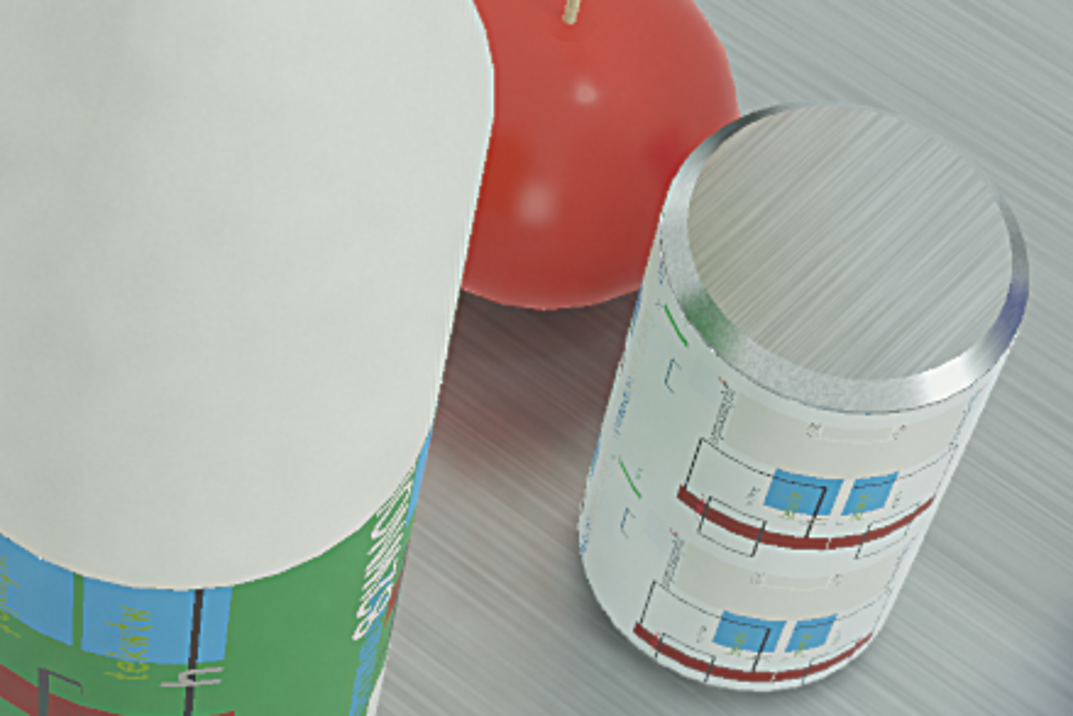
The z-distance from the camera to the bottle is 47 centimeters.
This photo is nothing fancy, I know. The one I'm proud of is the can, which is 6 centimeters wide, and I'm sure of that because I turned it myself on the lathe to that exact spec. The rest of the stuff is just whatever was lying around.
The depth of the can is 55 centimeters.
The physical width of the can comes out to 6 centimeters.
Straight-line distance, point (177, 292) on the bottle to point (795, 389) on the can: 16 centimeters.
